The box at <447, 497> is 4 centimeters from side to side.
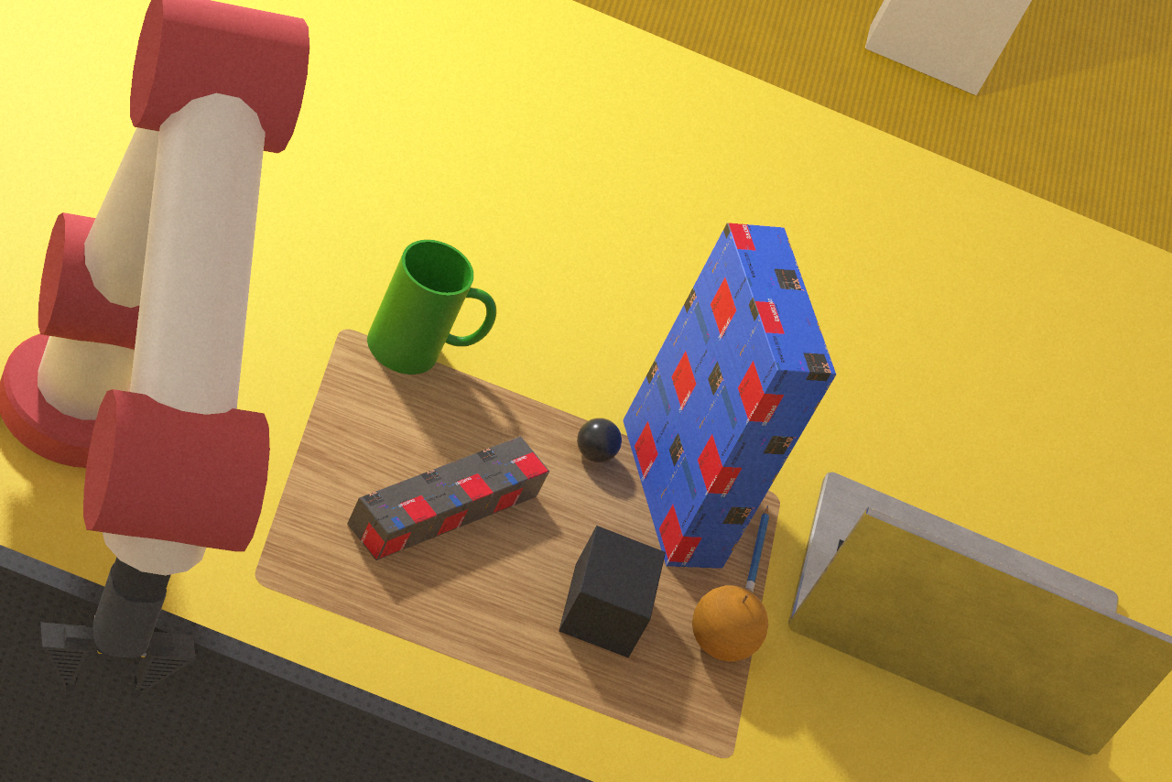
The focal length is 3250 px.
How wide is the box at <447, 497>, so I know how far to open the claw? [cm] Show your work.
Actual size ~ 4.0 cm (as stated)
No estimate is needed, so the answer is 4.0 cm.
